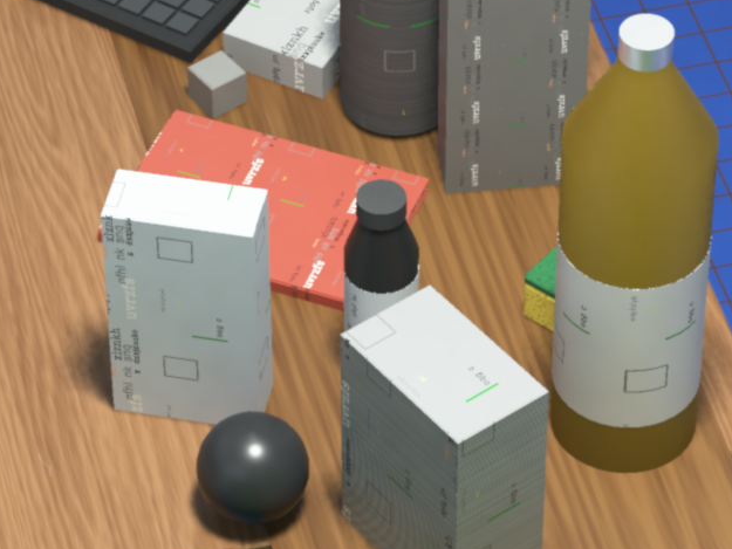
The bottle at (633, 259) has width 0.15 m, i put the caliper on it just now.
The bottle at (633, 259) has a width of 0.15 m.
